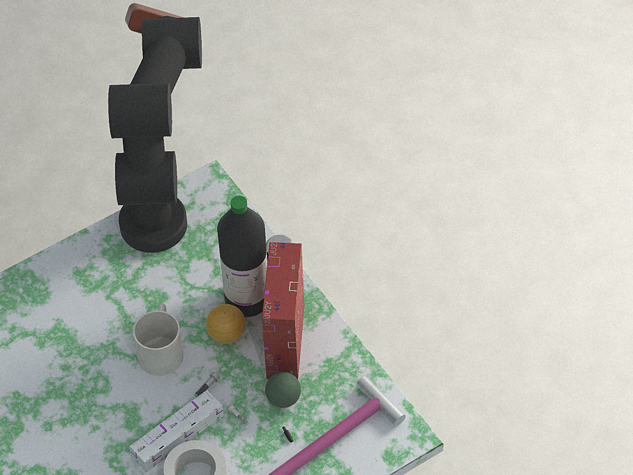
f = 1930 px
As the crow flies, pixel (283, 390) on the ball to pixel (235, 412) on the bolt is 0.3 feet.
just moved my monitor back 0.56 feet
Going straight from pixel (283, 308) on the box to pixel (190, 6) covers 5.8 feet.
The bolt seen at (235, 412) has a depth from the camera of 11.8 feet.
